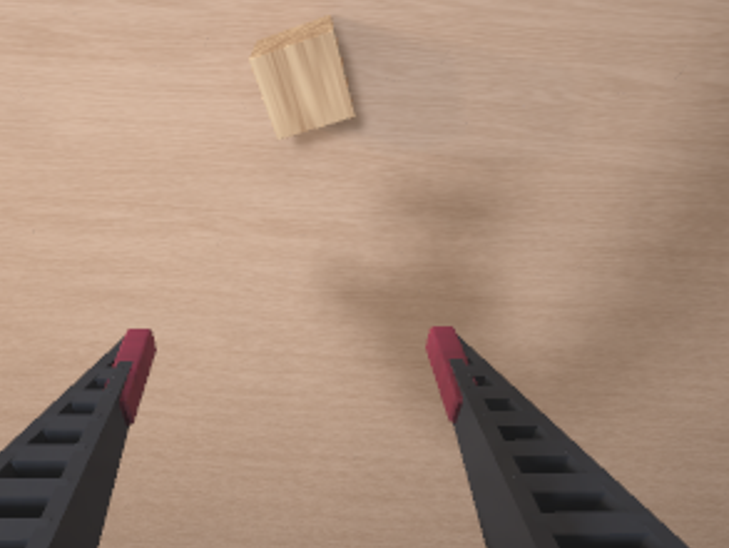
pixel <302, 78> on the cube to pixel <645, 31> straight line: 227 mm.
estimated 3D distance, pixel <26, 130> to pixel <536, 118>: 377 mm.
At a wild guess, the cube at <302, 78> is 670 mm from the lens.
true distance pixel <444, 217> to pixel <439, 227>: 10 mm.
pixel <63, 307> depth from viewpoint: 427 mm.
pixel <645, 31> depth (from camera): 337 mm.
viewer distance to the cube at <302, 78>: 278 mm.
